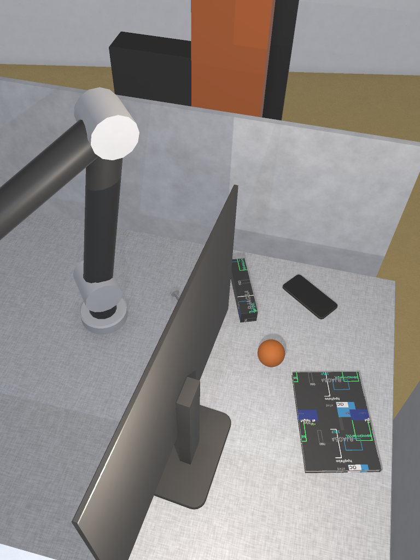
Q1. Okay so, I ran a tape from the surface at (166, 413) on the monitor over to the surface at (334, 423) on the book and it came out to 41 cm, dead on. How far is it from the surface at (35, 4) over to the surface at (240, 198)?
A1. about 223 cm

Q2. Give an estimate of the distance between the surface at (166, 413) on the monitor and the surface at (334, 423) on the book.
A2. 41 cm

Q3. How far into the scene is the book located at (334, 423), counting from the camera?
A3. about 100 cm

